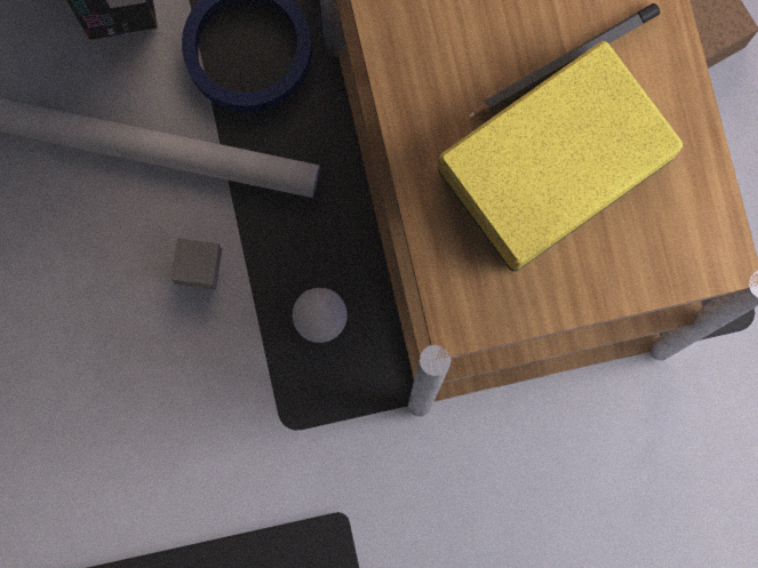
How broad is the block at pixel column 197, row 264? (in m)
0.032 m
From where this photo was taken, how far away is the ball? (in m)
1.355 m
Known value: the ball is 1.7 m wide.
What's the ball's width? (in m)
That 1.7 m doesn't fit this picture. I'd estimate 0.039 m.
